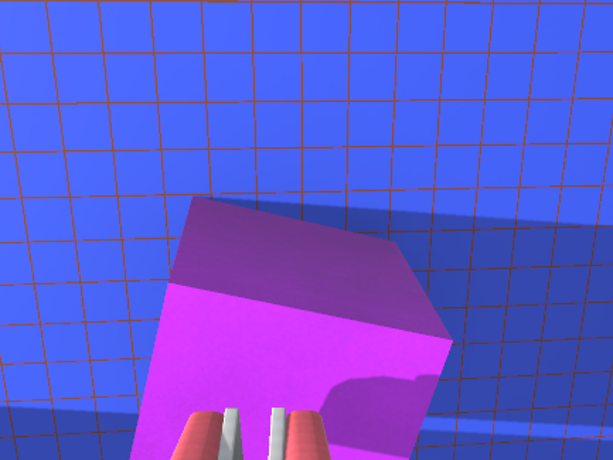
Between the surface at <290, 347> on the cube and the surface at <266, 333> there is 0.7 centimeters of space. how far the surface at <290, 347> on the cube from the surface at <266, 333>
0.7 centimeters
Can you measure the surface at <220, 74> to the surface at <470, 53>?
about 7.9 centimeters
